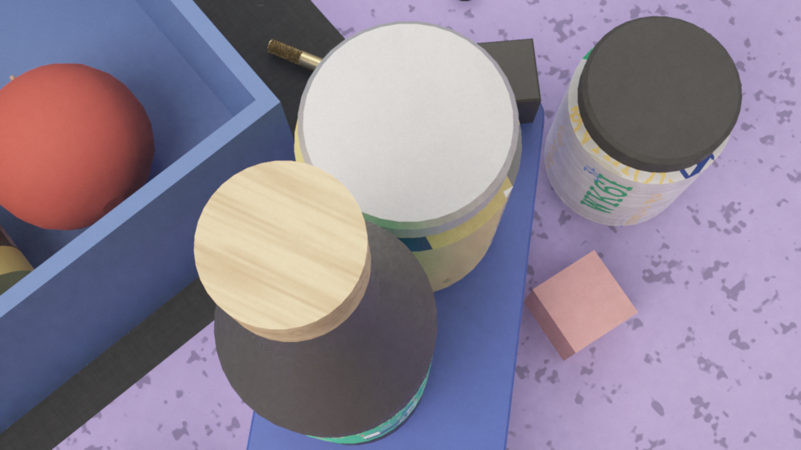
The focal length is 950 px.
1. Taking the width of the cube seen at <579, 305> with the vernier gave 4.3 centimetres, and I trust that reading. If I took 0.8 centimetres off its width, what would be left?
That comes to 3.5 centimetres.
